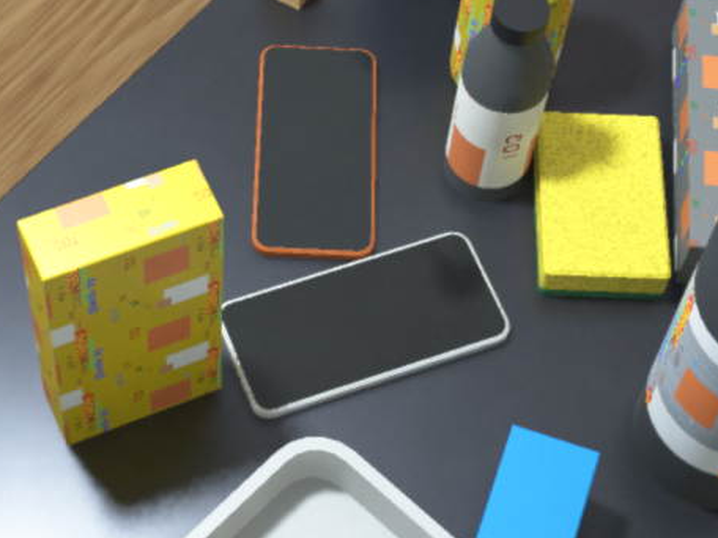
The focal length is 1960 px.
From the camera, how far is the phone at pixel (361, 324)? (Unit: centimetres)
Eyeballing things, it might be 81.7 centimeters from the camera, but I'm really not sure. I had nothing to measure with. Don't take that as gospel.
109.1 centimeters
